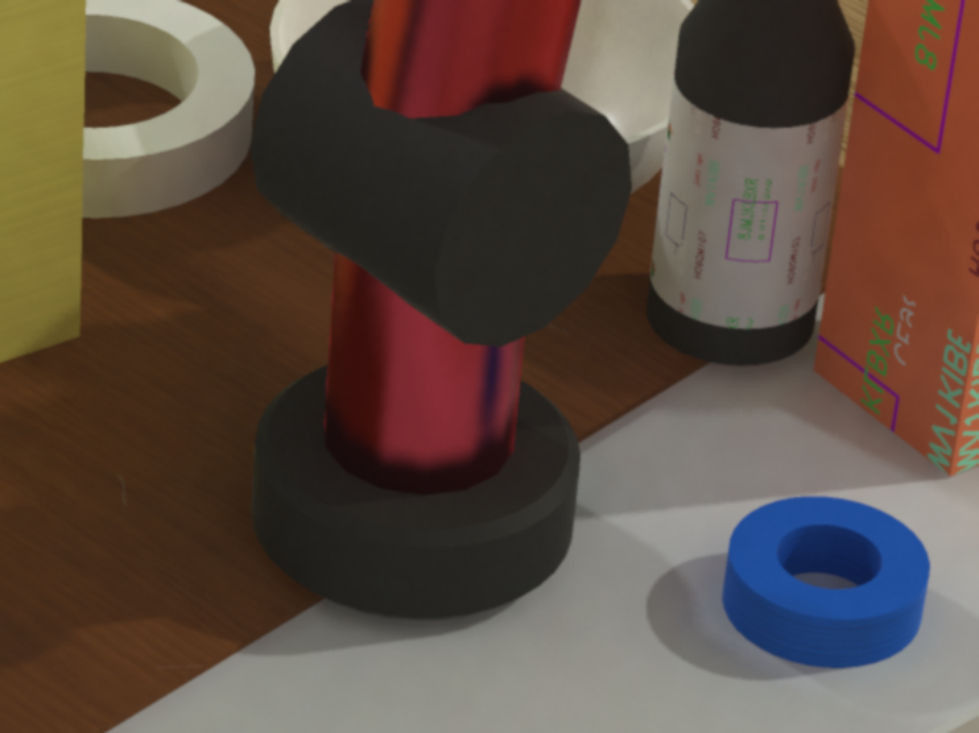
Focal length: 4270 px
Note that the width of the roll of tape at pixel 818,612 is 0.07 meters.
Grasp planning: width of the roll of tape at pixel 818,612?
0.07 meters.

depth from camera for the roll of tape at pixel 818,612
~1.49 meters.

